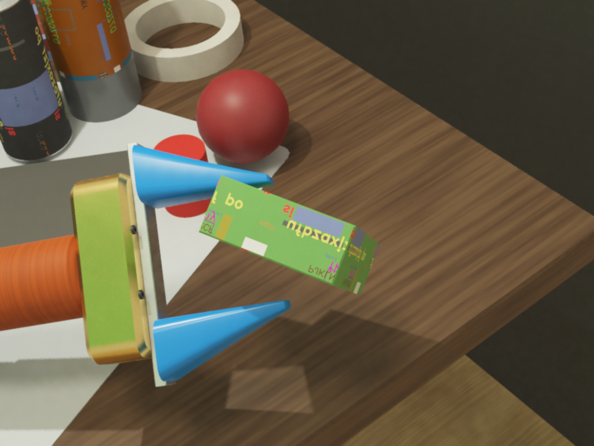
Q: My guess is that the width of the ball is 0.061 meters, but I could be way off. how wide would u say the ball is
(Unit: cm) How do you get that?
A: Depth: about 68.6 cm
Edge pixels: (201, 95), (284, 137)
Size in the image = sqrt((284 - 201)^2 + (137 - 95)^2) = 93 px
Focal length: about 980 px
Physical size = depth * size in the image / focal length = 68.6 * 93 / 980 = 6.5 cm
